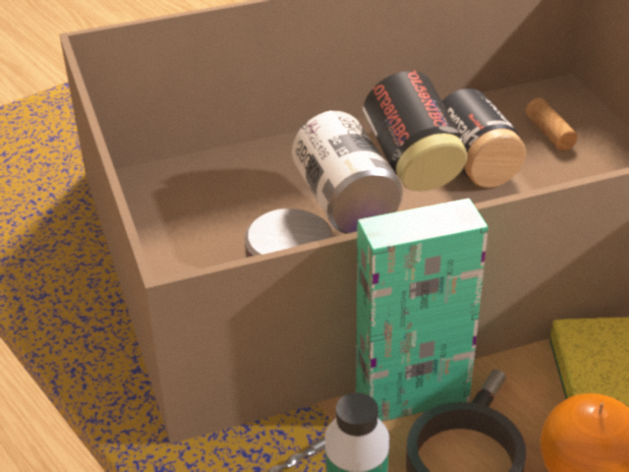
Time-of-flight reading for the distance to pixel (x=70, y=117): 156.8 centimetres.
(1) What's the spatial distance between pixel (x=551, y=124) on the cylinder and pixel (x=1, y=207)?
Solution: around 74.7 centimetres
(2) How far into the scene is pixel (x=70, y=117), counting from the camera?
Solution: 156.8 centimetres
